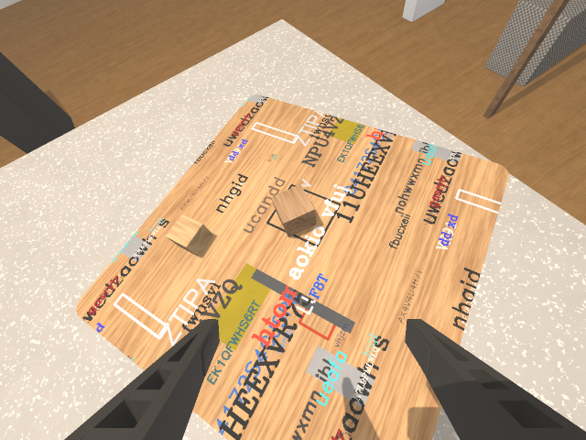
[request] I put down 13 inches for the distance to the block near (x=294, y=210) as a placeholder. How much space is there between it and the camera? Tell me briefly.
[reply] Maybe 13.6 inches.
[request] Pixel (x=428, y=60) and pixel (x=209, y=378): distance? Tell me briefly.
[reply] approx 80.9 inches
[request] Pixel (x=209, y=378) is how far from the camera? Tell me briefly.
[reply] 12.2 inches or so.
